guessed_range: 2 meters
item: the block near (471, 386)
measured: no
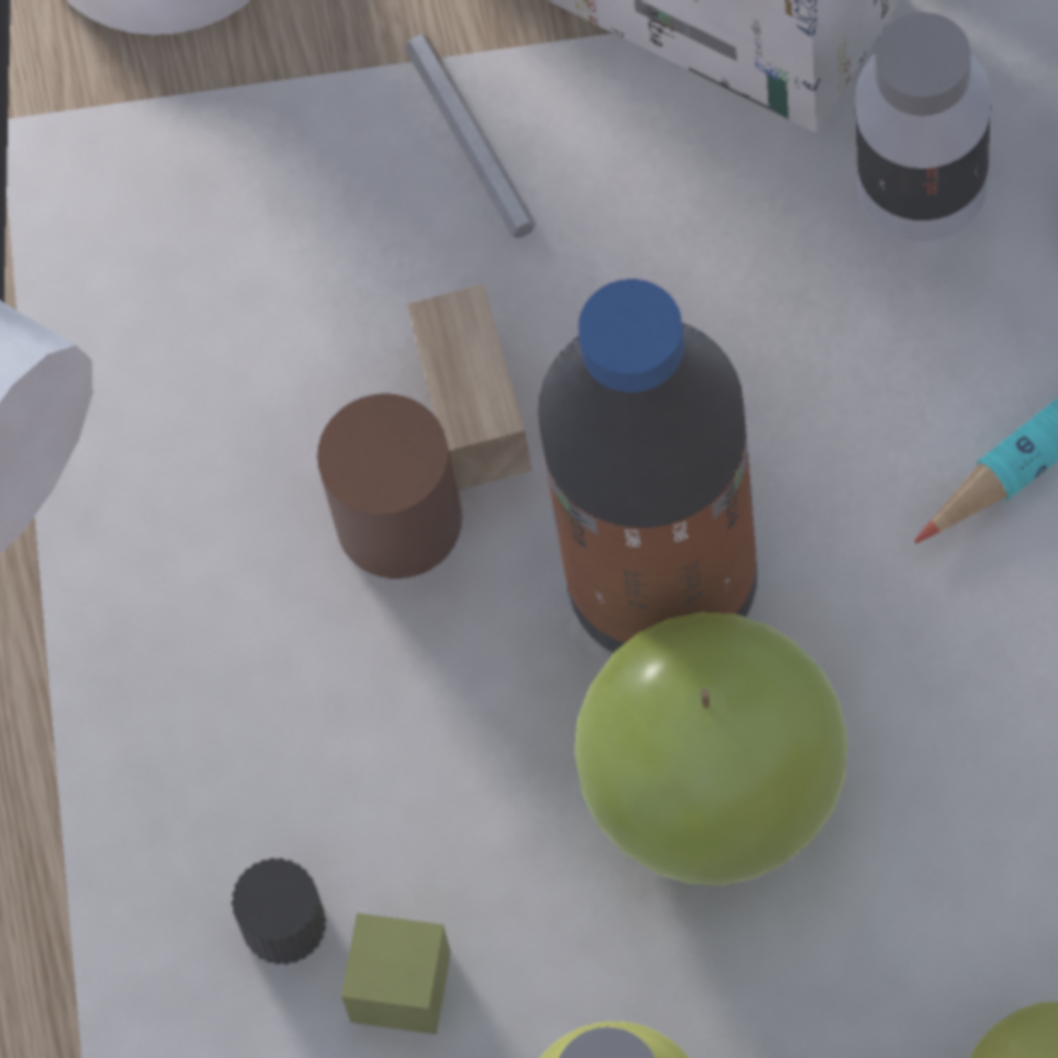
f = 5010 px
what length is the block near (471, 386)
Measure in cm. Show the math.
Distance ≈ 161.9 cm
Edges: (444, 295), (496, 479)
Span in the image = sqrt((496 - 444)^2 + (479 - 295)^2) = 191 px
Physical span = distance * span in the image / focal length = 161.9 * 191 / 5010 = 6.2 cm
